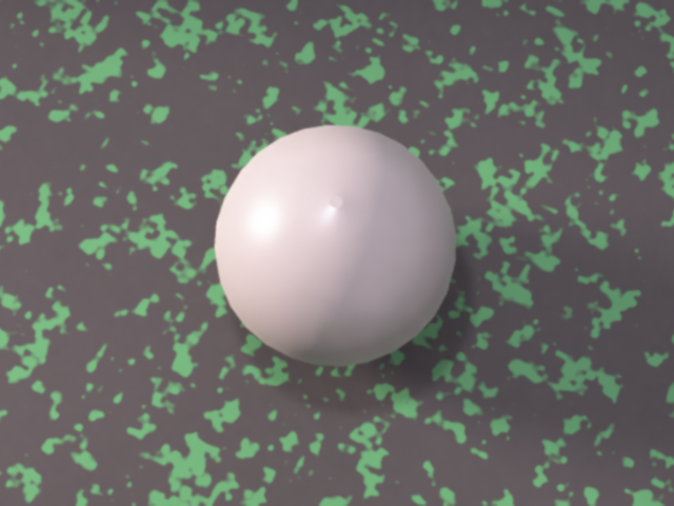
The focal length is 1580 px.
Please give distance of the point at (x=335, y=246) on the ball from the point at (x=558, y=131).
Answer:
12.2 cm
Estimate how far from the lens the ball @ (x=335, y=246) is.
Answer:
43.8 cm
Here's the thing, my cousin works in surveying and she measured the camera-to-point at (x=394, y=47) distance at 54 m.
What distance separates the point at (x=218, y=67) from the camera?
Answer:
53.4 cm
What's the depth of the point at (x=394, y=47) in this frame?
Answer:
Roughly 53.7 cm. The 54 m figure must have the wrong number or unit.
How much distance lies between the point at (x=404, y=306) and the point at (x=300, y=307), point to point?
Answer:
3 cm
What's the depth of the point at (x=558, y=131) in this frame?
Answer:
52.7 cm
